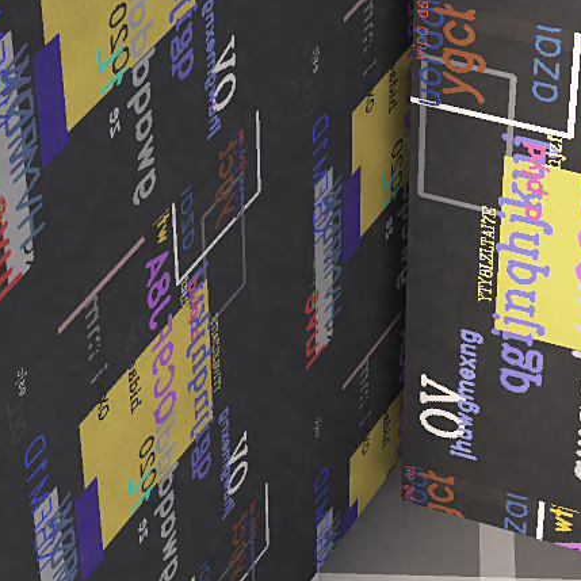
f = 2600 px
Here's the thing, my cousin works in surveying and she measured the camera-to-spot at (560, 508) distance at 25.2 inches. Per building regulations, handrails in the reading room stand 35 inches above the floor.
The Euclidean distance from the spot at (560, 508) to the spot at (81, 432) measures 7.1 inches.
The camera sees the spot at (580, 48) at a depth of 21.5 inches.
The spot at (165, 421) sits 20.9 inches from the camera.
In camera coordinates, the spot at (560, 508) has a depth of 25.2 inches.
